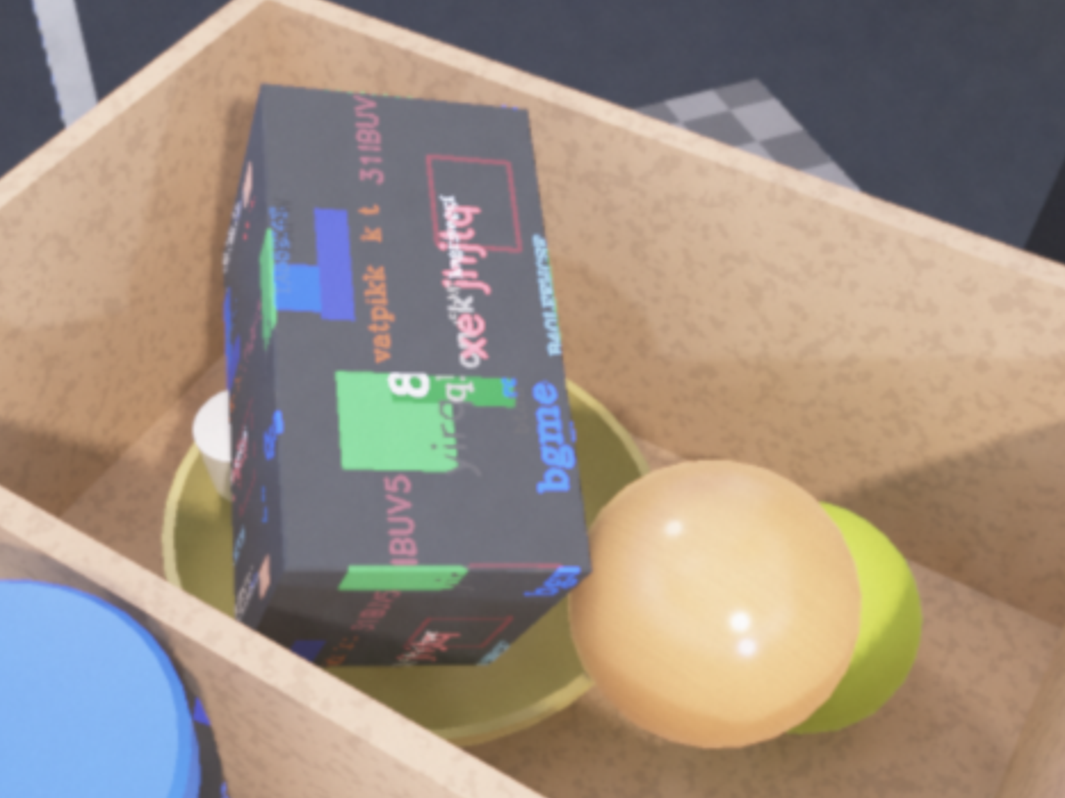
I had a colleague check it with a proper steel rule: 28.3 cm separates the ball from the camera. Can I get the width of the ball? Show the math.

Depth = 28.3 cm (as stated)
Opposite edges: (592, 564), (853, 648)
Span in the image = sqrt((853 - 592)^2 + (648 - 564)^2) = 274 px
Focal length ≈ 1320 px
Actual span = depth * span in the image / focal length = 28.3 * 274 / 1320 = 5.9 cm
